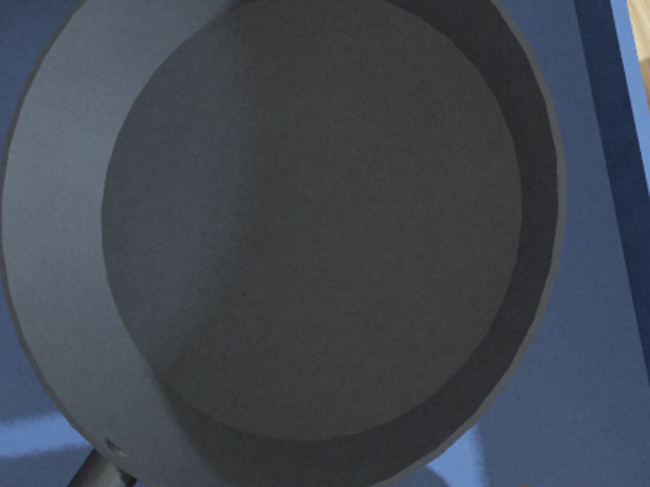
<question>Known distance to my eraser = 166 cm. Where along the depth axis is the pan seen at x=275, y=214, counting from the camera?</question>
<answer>It's 69 cm away.</answer>
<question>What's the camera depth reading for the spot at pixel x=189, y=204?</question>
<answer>The spot at pixel x=189, y=204 sits about 70 cm away.</answer>
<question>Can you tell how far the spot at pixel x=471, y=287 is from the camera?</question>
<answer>I'd say 65 cm.</answer>
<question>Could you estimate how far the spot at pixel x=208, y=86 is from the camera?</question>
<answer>It's about 70 cm away.</answer>
